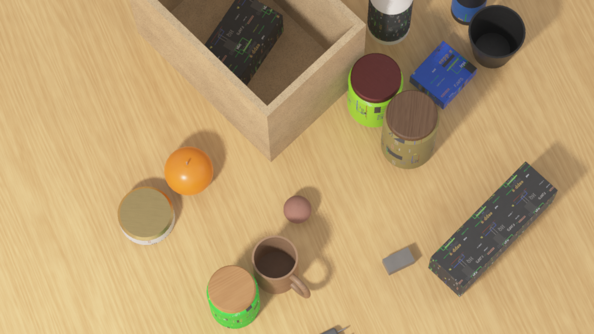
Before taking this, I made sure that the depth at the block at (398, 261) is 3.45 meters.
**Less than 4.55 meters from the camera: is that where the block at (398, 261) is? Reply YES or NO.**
YES.

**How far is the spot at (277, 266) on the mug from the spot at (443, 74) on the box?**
0.5 meters.

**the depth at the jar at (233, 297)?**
3.31 meters.

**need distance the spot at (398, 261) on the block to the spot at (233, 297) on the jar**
0.34 meters.

